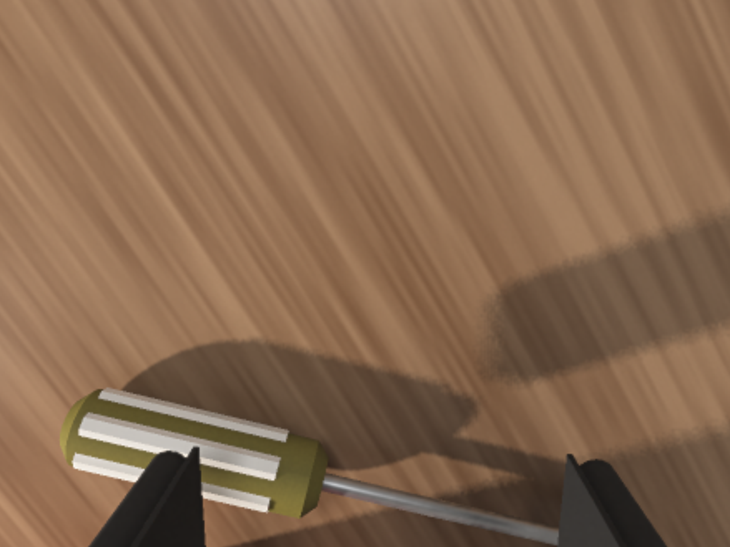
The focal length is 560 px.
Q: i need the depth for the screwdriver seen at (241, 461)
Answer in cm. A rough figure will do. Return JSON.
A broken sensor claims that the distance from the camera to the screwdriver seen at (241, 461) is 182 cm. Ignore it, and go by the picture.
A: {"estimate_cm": 12}
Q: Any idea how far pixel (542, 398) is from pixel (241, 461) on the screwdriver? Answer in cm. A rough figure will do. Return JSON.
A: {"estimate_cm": 7}
